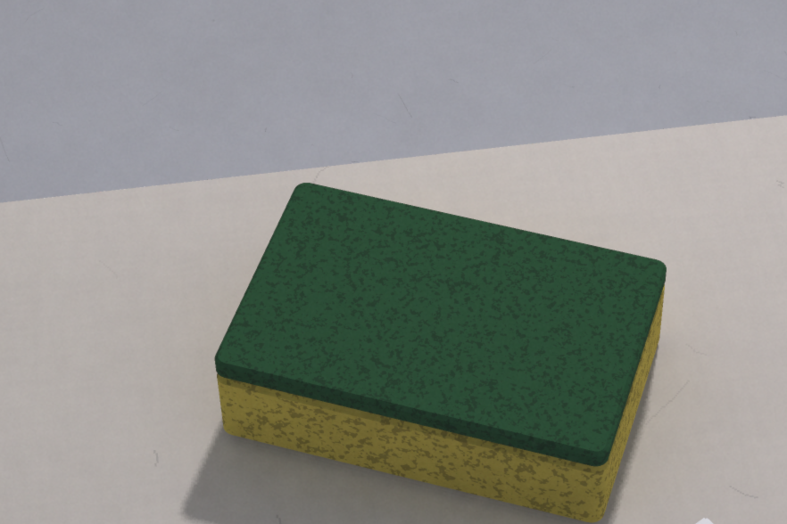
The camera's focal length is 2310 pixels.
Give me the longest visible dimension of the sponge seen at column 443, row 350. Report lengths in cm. 10.8 cm
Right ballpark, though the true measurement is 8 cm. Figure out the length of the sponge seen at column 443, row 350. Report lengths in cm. 8 cm
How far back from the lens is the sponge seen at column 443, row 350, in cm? 44.3 cm
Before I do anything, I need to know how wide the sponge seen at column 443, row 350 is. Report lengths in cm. 5.5 cm
